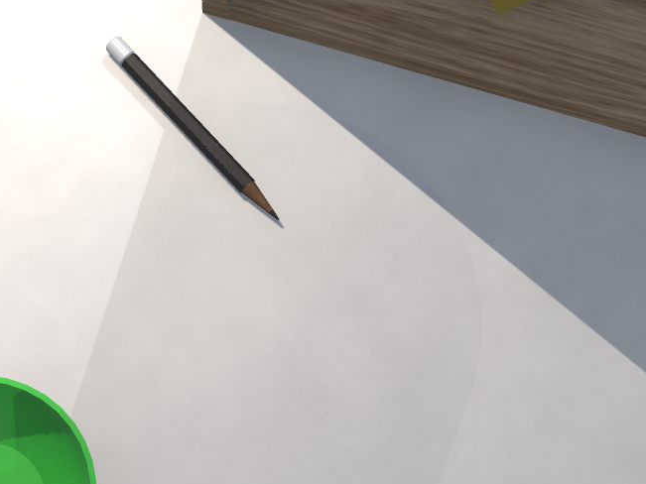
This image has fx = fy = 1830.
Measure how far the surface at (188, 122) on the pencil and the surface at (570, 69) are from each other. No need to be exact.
21 centimeters.
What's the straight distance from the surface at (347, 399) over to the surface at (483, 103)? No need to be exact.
18 centimeters.
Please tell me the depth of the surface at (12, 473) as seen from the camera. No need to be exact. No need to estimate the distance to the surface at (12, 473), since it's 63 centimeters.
63 centimeters.
